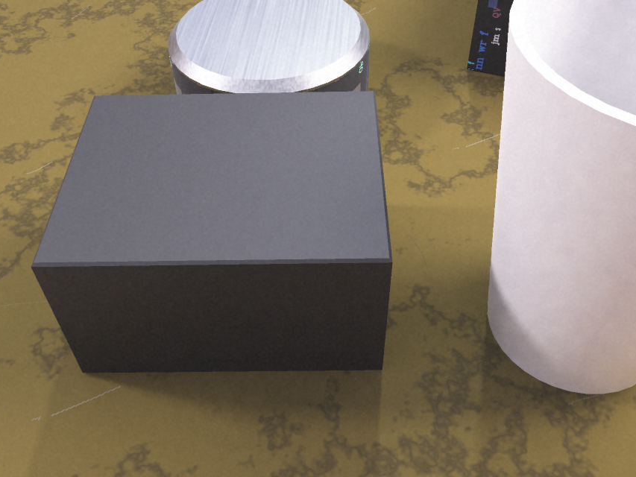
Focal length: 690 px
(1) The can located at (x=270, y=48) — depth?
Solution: Around 278 millimeters
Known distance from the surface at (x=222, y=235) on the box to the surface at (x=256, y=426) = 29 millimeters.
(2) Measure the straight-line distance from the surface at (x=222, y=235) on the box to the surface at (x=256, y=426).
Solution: 29 millimeters
